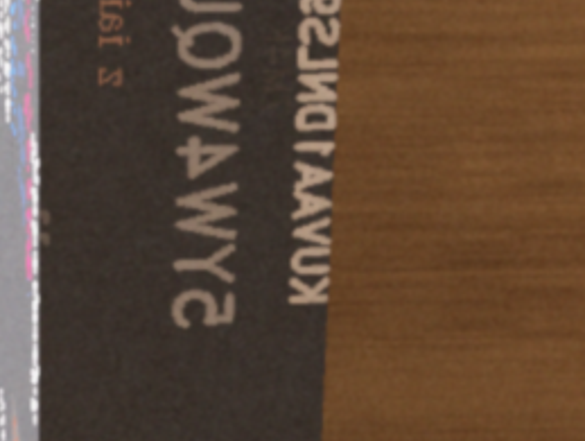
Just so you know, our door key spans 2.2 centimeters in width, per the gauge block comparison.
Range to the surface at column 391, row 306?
95.8 centimeters.
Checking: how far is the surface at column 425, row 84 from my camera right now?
92.9 centimeters.
